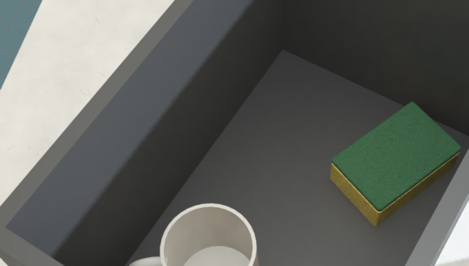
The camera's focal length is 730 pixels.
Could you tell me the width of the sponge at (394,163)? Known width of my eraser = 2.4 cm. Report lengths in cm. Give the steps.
Depth: about 69.7 cm
Opposite edges: (371, 130), (419, 193)
Apparent size = sqrt((419 - 371)^2 + (193 - 130)^2) = 79 px
Physical size = depth * apparent size / focal length = 69.7 * 79 / 730 = 7.5 cm
